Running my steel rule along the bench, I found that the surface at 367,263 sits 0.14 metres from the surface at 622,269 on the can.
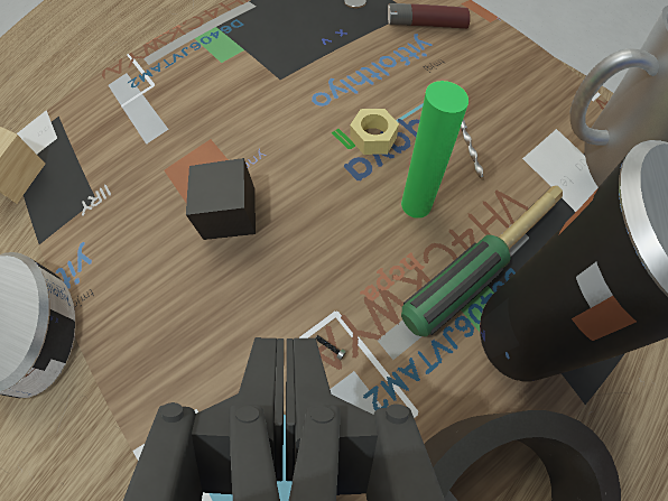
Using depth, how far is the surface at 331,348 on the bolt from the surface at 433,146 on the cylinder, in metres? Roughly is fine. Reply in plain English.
Measured point to point, the surface at 331,348 on the bolt and the surface at 433,146 on the cylinder are 0.1 metres apart.
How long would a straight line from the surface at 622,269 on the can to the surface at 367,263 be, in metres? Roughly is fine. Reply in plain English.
From the surface at 622,269 on the can to the surface at 367,263 it is 0.14 metres.
